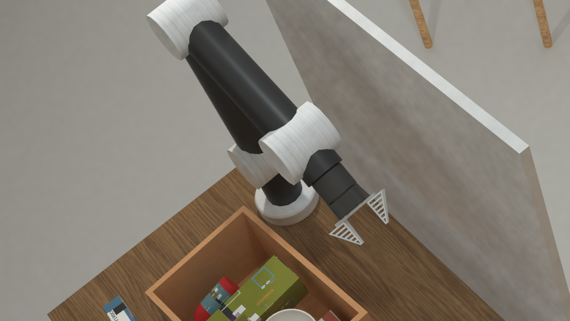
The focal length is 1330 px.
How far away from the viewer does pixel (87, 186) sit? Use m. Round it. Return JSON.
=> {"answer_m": 4.3}
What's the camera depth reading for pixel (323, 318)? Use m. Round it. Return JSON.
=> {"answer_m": 2.5}
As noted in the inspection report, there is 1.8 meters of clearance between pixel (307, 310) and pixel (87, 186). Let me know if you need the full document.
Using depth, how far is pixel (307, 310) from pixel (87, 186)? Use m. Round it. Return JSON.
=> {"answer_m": 1.8}
